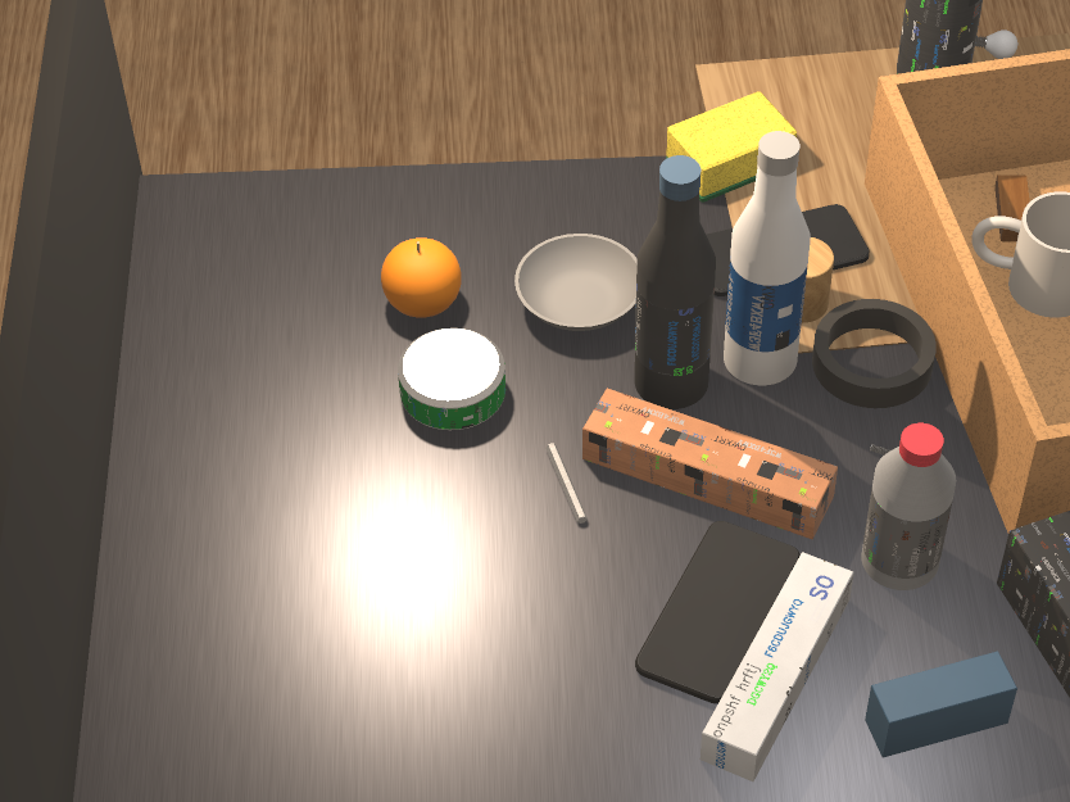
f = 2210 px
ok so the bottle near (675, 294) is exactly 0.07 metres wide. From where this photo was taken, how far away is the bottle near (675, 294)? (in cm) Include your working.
Real span = 7.0 cm (given)
Endpoints: (636, 281), (713, 283)
Apparent span = sqrt((713 - 636)**2 + (283 - 281)**2) = 77 px
Distance from the camera = focal length * real span / apparent span = 2210 * 7.0 / 77 = 200.9 cm
